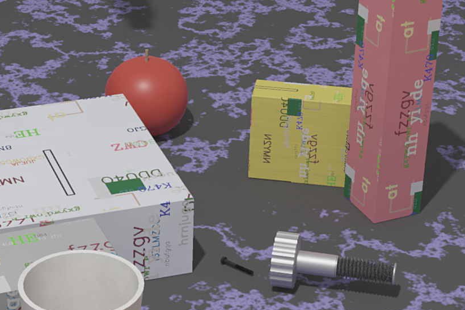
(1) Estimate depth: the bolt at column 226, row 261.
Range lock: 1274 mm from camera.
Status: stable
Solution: 1274 mm
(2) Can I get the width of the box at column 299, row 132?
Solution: about 82 mm
